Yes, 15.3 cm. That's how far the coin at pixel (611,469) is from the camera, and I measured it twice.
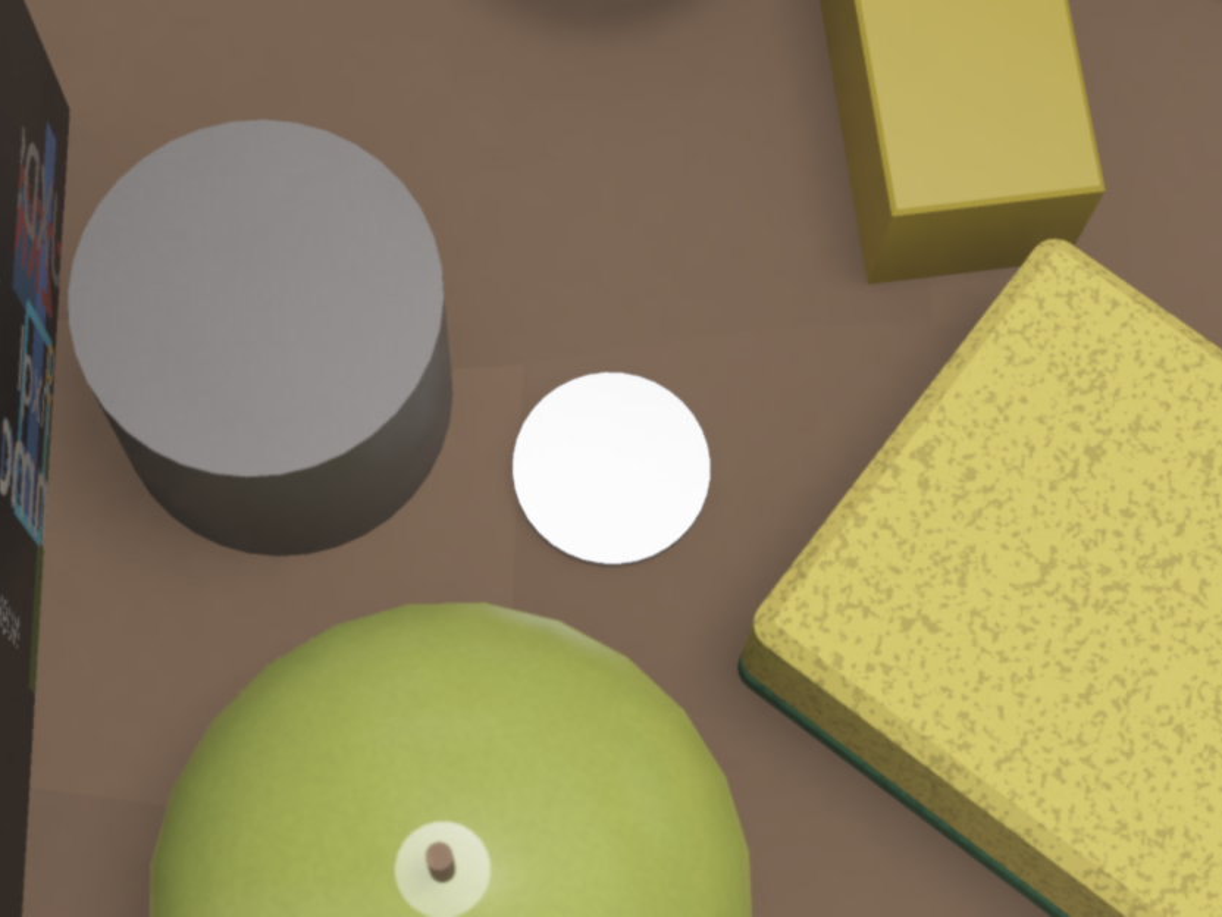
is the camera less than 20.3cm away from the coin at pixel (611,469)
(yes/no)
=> Yes
